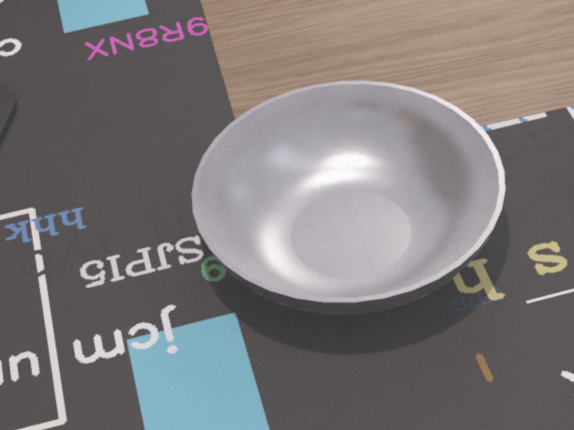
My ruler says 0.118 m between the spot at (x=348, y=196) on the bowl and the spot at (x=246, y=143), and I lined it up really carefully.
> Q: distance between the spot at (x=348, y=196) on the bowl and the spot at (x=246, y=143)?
0.118 m
